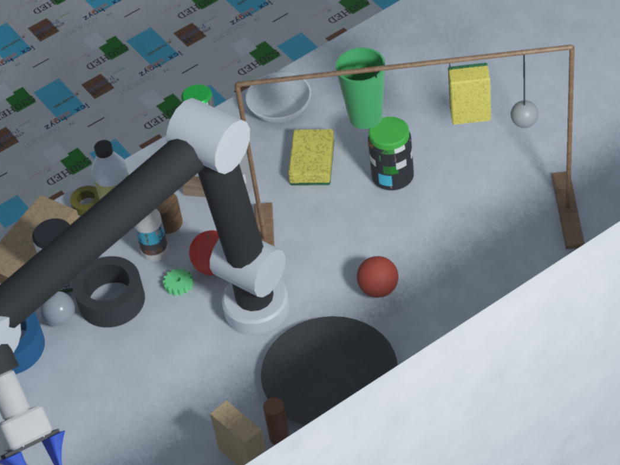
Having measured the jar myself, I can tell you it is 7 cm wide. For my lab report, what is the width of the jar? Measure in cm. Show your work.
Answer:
Physical size = 7.0 cm (your figure)
So the width is 7.0 cm.
